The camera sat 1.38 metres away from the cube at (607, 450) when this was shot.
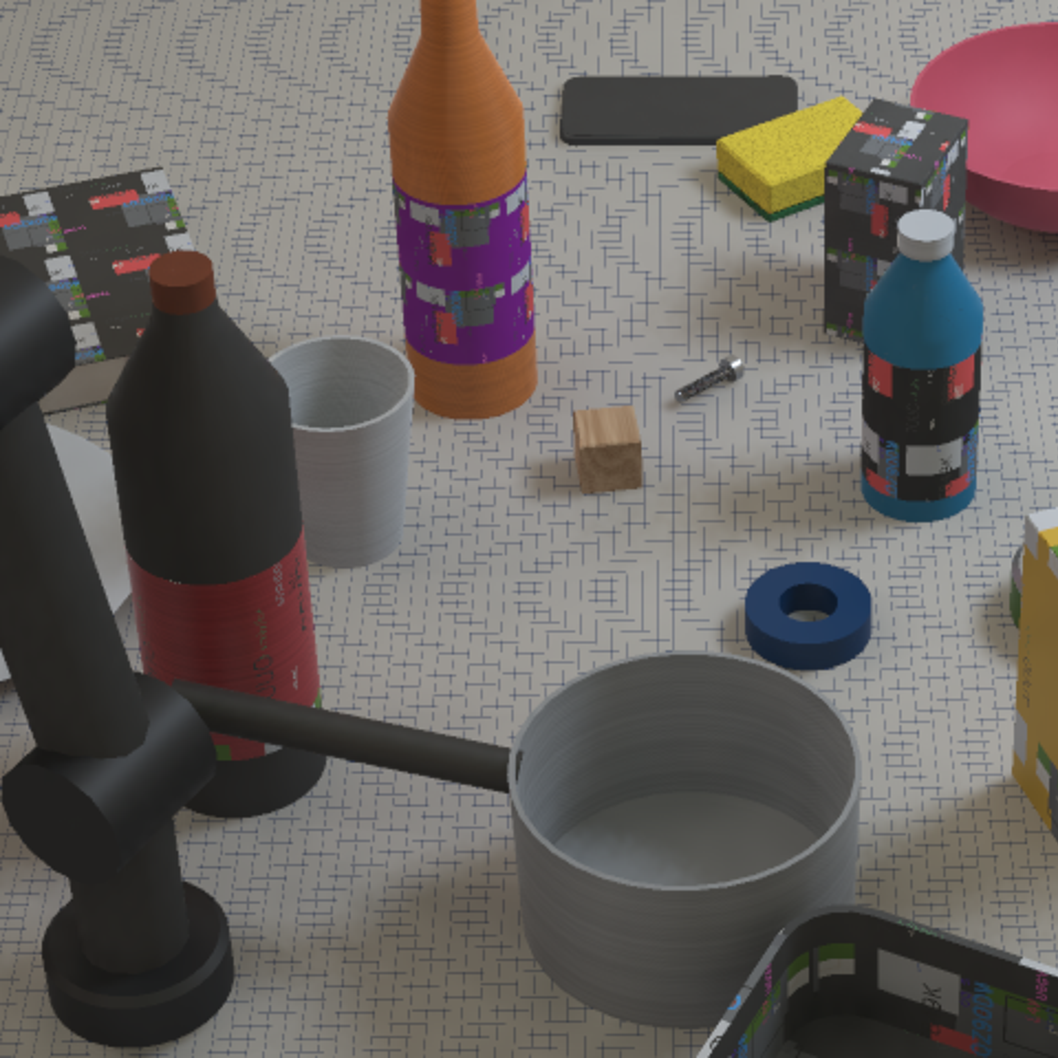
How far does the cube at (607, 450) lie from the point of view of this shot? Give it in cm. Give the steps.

Distance = 138.0 cm (from the question)
There's nothing to calculate: the depth is 138.0 cm.
